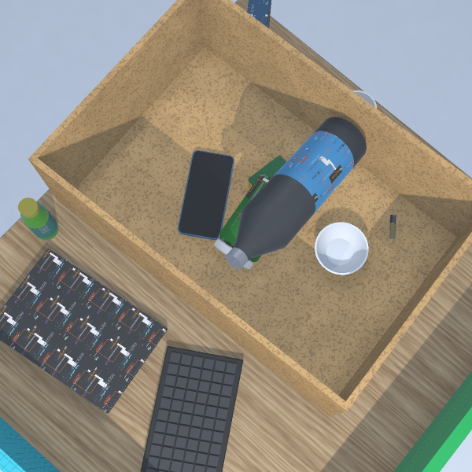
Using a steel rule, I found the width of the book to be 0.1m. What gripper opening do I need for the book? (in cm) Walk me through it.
True size ≈ 10.0 cm (your figure)
So the width is 10.0 cm.
